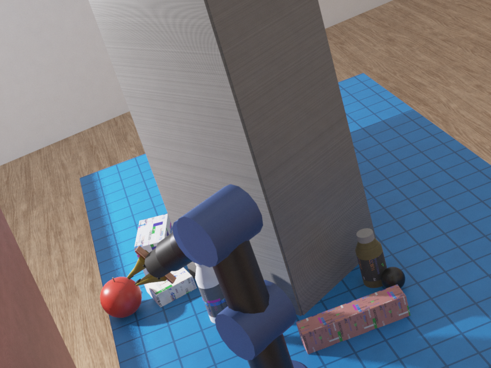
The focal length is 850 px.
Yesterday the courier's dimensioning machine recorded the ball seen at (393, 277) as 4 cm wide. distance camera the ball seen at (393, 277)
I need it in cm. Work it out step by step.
Physical span = 4.0 cm (from the question)
Edge pixels: (381, 277), (404, 277)
Span in pixels = 404 - 381 = 23 px
Depth = focal length * physical span / span in pixels = 850 * 4.0 / 23 = 147.8 cm
